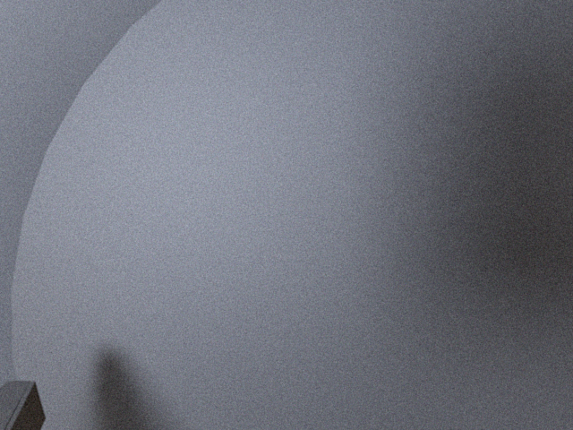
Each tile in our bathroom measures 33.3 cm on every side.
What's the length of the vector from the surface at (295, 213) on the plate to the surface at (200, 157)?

Looks like 1.8 cm.

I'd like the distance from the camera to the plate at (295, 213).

The camera is 9.9 cm from the plate at (295, 213).

